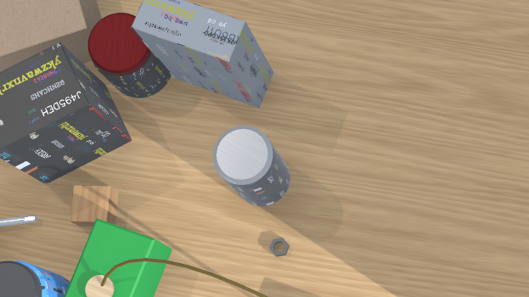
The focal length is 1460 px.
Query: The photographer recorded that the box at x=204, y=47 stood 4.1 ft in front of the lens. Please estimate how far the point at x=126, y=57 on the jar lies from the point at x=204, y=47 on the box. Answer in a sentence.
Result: I get 0.4 ft.
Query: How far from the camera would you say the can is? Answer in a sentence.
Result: The camera is 4.2 ft from the can.
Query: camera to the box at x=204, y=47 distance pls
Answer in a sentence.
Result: That's 4.1 ft.
